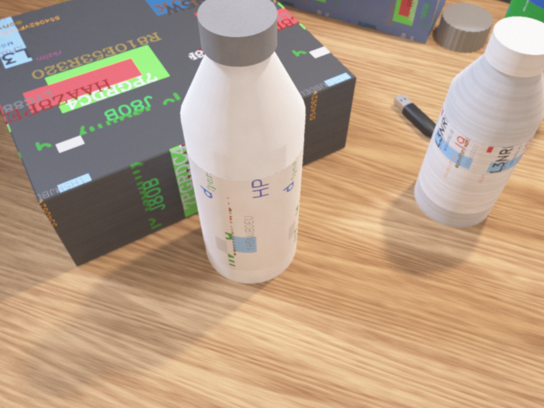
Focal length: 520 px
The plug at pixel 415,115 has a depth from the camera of 37.8 centimeters.
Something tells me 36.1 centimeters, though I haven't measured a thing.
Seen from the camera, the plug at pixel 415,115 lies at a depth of 37.8 centimeters.
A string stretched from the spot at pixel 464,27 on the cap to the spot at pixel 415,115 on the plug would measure 10.8 centimeters.
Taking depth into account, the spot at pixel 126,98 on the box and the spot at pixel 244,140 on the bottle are 12.5 centimeters apart.
